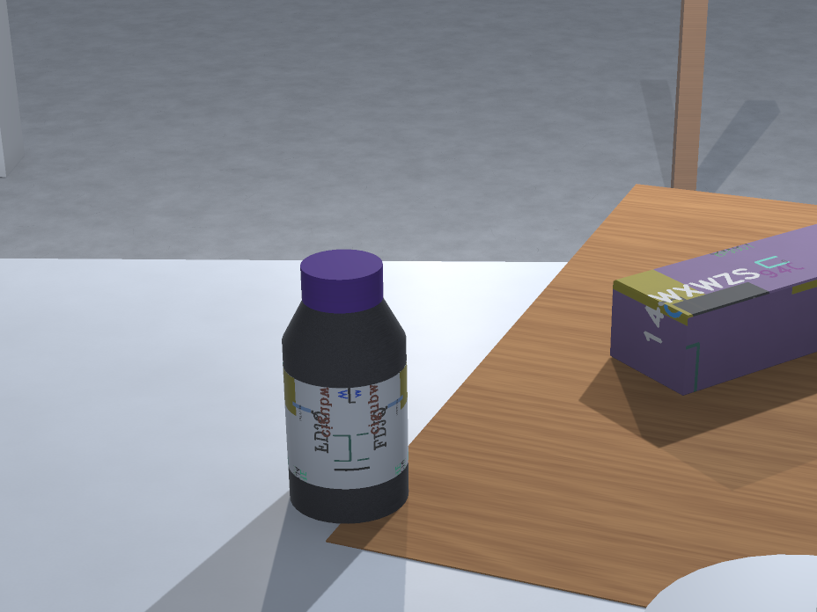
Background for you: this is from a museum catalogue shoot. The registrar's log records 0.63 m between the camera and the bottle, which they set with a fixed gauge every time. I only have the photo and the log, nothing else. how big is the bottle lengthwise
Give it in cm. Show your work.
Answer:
Depth ~ 63.0 cm (your figure)
Opposite edges: (341, 249), (348, 523)
Apparent size = sqrt((348 - 341)**2 + (523 - 249)**2) = 274 px
Focal length ~ 1690 px
True size = depth * apparent size / focal length = 63.0 * 274 / 1690 = 10.2 cm
